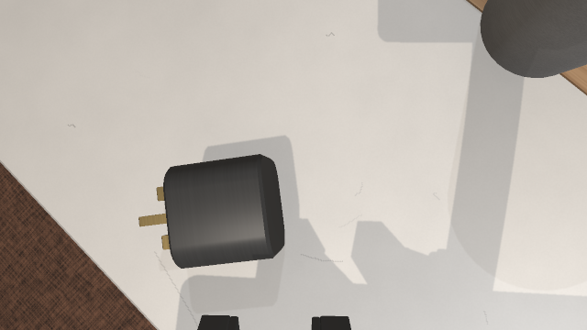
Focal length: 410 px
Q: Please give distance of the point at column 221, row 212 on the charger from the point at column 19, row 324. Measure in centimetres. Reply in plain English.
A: I'd say 128.6 cm.
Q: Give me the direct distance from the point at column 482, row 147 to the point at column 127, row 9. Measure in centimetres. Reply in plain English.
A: It comes to 18.5 cm.
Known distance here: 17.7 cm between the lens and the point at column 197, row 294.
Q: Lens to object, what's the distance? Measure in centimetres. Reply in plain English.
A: The camera is 17.7 cm from the point at column 197, row 294.
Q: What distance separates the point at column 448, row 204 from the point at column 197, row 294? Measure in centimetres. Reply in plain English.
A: 11.4 cm
